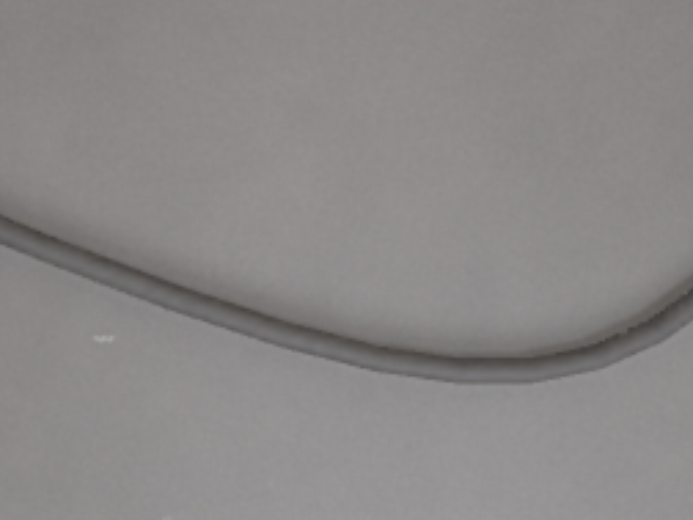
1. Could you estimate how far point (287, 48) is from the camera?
Around 220 millimeters.
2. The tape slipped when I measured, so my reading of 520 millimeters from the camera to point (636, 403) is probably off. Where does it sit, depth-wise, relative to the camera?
Around 237 millimeters.
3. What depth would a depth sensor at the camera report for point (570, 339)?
Around 234 millimeters.
